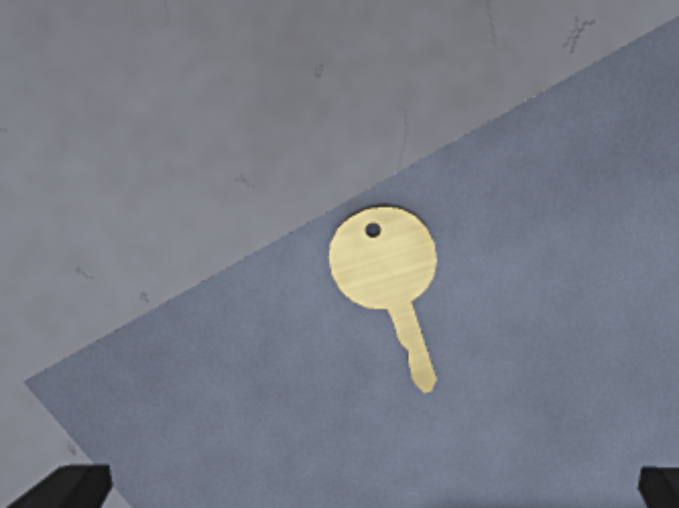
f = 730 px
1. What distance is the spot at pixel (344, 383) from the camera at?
Approx. 7.8 inches.
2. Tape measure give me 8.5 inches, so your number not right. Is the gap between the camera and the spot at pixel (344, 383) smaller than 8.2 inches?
Nope.
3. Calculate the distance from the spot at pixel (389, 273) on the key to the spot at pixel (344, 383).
Approx. 1.5 inches.
